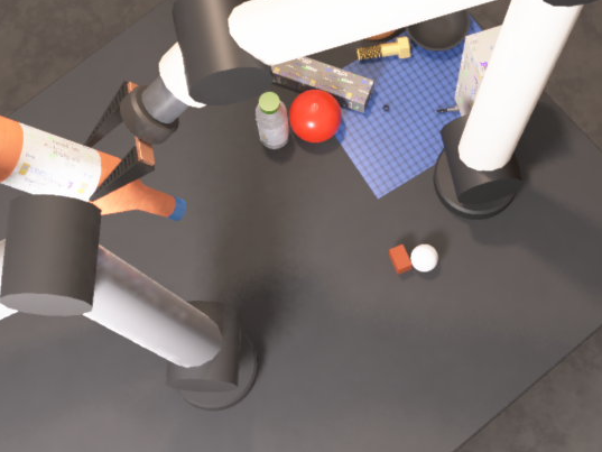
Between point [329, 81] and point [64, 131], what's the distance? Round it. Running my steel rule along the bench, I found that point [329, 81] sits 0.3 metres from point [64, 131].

0.3 metres

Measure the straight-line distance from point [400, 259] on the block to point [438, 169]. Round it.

0.1 metres

